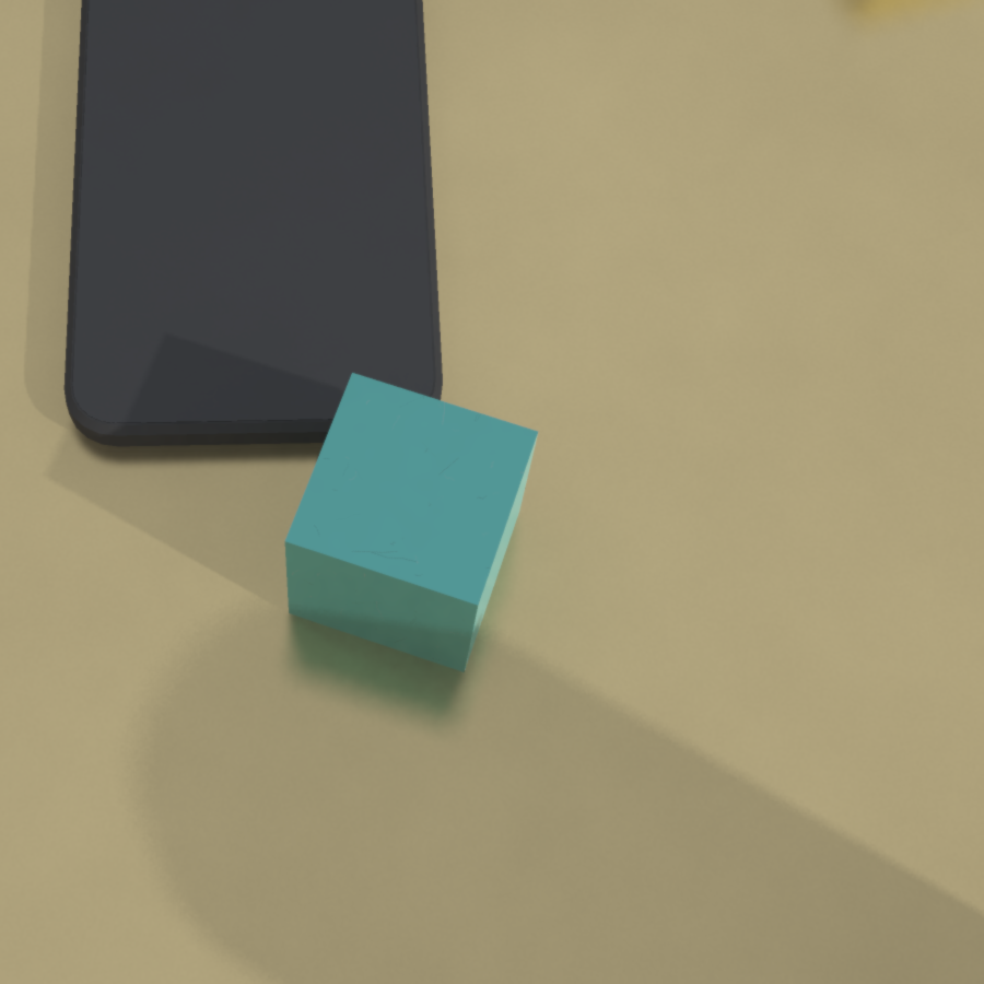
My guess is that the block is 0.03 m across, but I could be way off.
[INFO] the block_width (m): 0.037
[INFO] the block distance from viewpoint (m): 0.324
